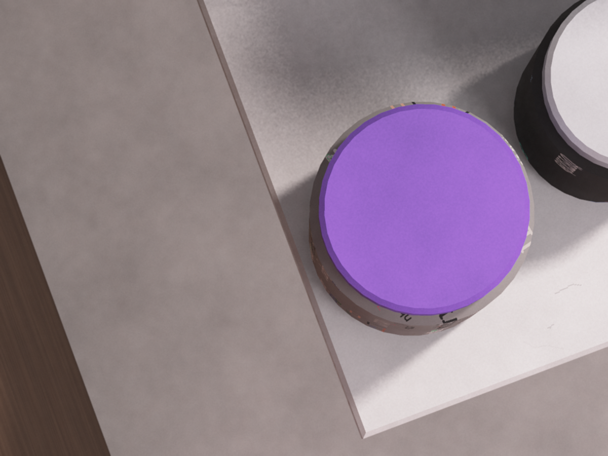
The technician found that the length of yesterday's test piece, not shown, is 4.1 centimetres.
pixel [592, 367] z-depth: 183 centimetres
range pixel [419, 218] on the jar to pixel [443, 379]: 13 centimetres
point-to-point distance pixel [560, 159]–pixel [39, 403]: 57.1 centimetres
